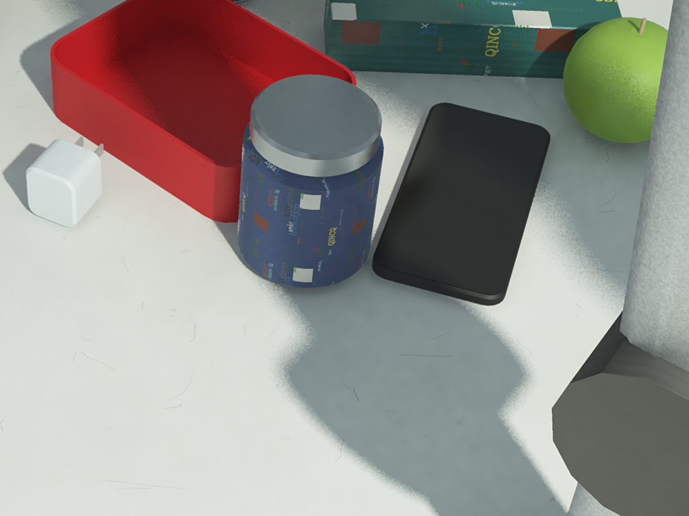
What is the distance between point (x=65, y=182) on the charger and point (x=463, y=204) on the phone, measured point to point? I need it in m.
0.223
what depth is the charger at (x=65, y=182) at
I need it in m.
0.824
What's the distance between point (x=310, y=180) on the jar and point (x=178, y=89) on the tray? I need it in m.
0.192
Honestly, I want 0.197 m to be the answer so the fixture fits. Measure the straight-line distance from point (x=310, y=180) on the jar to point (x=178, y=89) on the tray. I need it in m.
0.192
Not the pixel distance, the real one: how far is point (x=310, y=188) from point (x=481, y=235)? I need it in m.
0.13
